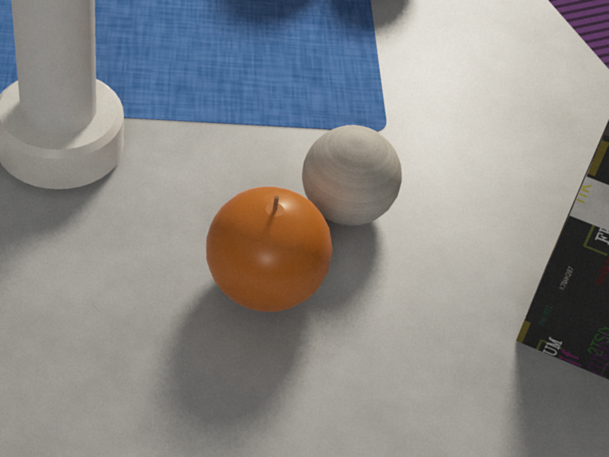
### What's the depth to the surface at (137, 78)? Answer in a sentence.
The camera depth at the surface at (137, 78) is 819 mm.

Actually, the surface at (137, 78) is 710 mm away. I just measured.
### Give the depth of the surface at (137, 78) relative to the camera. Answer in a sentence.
The distance between the lens and the surface at (137, 78) is 710 mm.

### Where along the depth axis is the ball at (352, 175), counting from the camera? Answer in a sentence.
Relative to the camera, the ball at (352, 175) sits at a depth of 611 mm.

